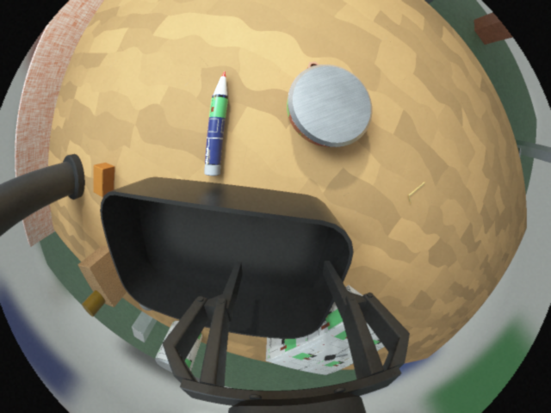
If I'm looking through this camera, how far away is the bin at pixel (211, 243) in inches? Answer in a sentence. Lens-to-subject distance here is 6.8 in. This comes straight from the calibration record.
That's given as 6.8 in.
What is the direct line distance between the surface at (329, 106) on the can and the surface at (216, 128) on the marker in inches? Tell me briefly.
3.4 in
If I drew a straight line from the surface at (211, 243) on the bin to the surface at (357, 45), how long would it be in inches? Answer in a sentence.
It comes to 9.6 in.
